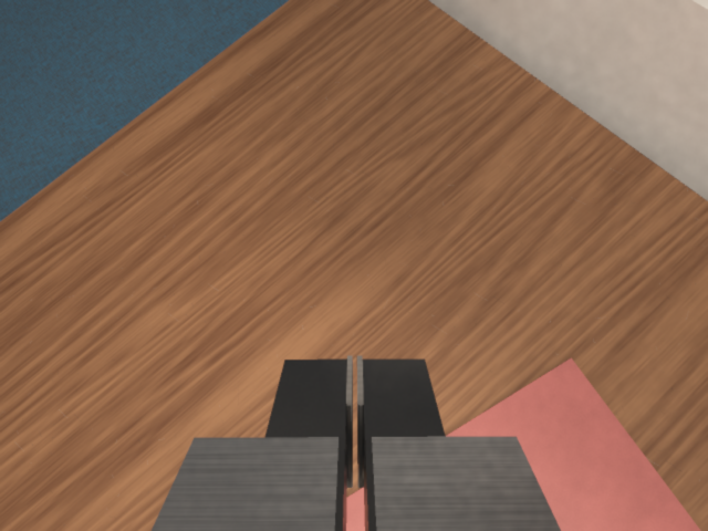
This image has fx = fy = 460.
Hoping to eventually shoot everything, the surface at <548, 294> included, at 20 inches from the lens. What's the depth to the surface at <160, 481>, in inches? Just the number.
14.2
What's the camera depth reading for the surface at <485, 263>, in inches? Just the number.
15
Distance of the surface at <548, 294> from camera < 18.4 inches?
Yes
